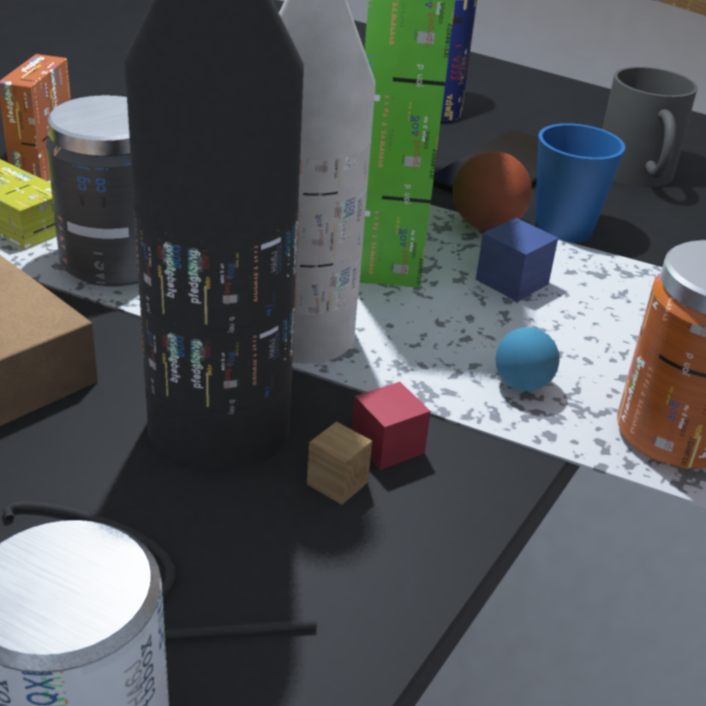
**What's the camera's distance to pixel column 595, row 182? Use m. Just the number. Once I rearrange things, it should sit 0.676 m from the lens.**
0.832

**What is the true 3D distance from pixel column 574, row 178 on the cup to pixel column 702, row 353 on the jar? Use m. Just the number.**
0.289

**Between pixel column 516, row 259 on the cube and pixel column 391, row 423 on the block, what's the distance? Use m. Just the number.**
0.224

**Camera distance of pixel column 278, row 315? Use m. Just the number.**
0.562

